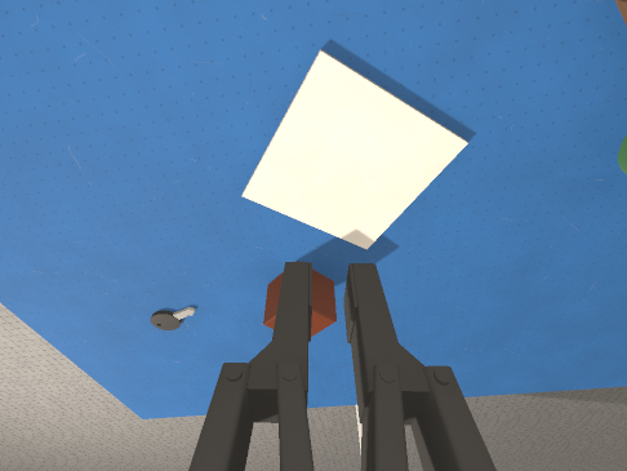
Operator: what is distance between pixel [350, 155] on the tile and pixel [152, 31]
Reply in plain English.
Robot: The distance from pixel [350, 155] on the tile to pixel [152, 31] is 119 mm.
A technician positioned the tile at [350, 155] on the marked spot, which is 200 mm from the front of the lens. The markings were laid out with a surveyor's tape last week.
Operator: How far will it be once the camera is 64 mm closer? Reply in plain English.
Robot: That would be 136 mm.
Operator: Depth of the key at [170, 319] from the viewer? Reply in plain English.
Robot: In camera coordinates, the key at [170, 319] has a depth of 319 mm.
